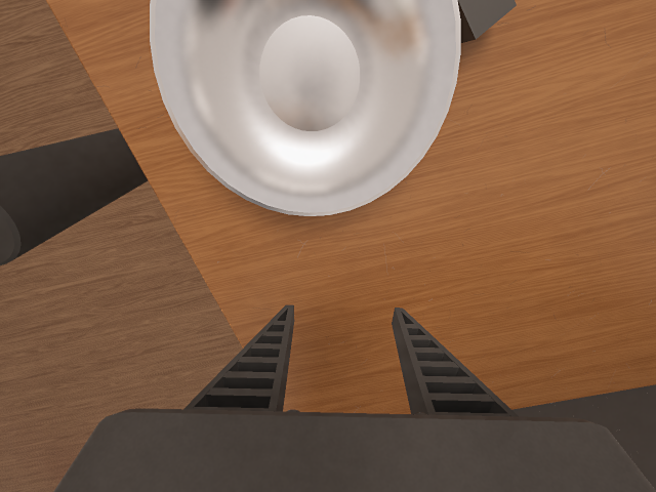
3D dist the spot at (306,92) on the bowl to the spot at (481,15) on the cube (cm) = 12.6
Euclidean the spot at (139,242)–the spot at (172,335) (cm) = 54.4
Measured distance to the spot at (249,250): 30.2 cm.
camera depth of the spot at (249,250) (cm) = 30.2
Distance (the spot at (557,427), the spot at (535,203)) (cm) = 27.5
